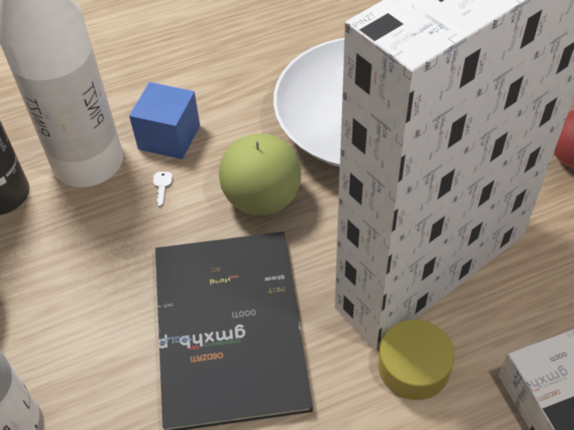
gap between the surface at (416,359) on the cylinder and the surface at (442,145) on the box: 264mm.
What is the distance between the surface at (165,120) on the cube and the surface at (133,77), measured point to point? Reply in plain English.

I get 173mm.

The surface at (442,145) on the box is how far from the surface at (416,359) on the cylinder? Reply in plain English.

I'll go with the given 264mm.

